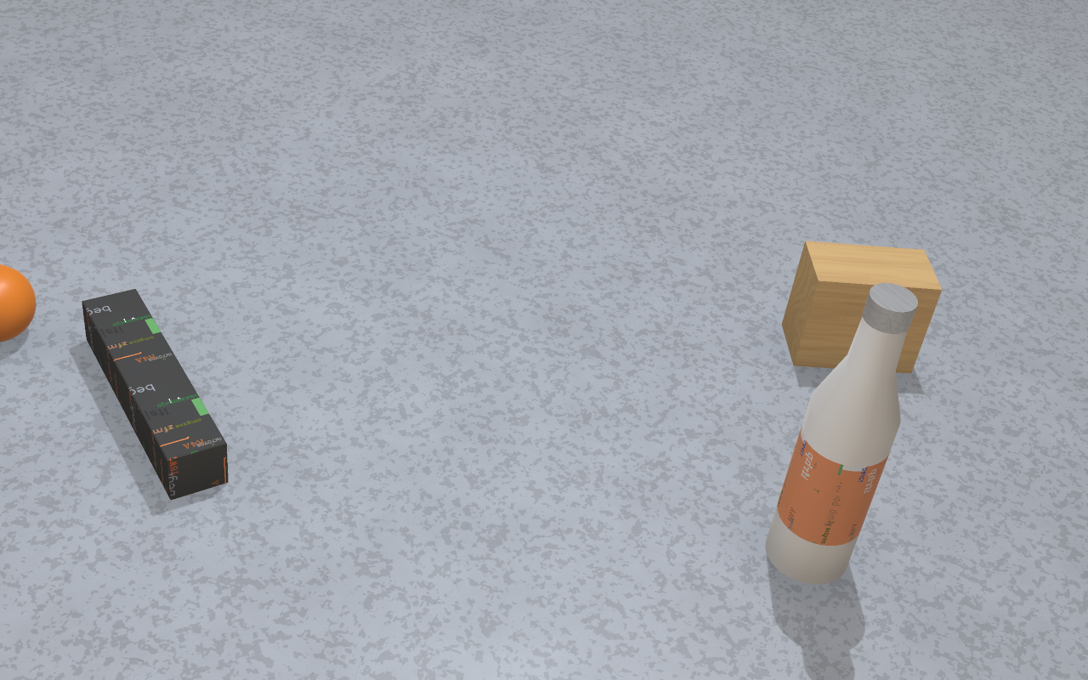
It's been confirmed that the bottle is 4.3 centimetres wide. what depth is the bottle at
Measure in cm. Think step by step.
Physical size = 4.3 cm (as stated)
Endpoints: (804, 418), (890, 447)
Size in pixels = √((890 − 804)² + (447 − 418)²) = 91 px
Focal length ≈ 1350 px
Depth = focal length × physical size / size in pixels = 1350 × 4.3 / 91 = 63.8 cm
